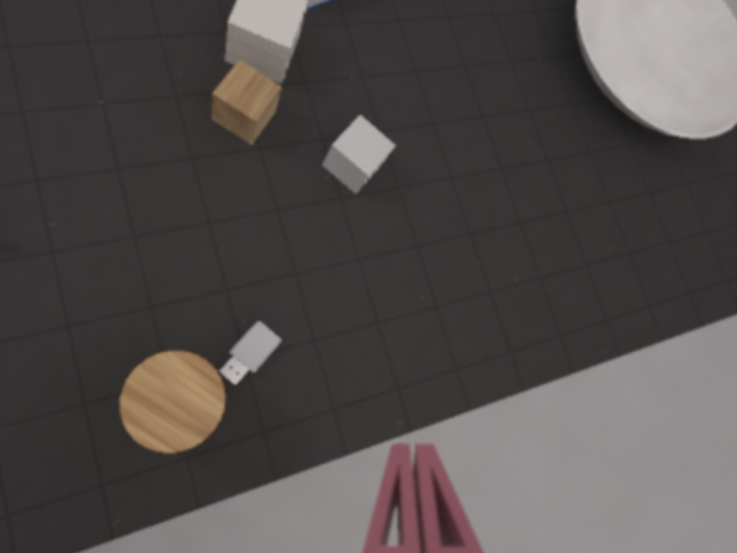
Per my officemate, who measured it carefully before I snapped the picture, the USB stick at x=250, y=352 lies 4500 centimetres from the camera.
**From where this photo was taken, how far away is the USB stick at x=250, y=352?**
That 4500 centimetres doesn't fit this picture. I'd estimate 32 centimetres.

